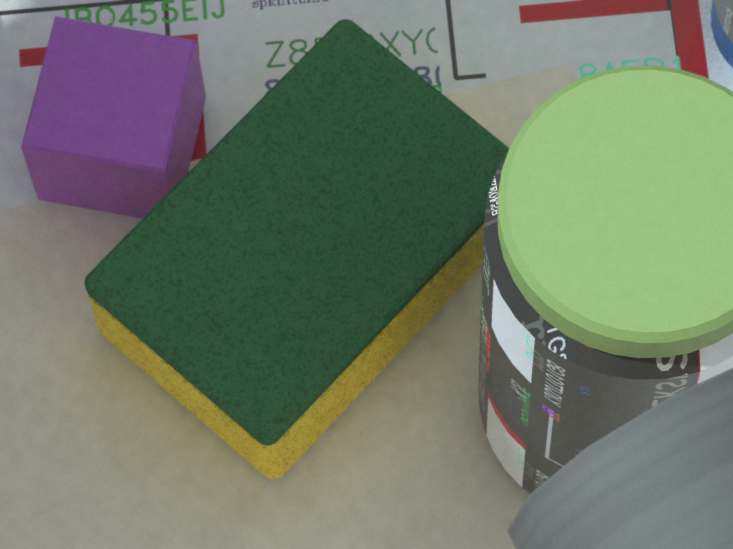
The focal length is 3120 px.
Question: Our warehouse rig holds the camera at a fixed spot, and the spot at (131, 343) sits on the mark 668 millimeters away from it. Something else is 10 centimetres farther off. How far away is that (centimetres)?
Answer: 76.8 centimetres

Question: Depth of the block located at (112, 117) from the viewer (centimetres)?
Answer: 67 centimetres

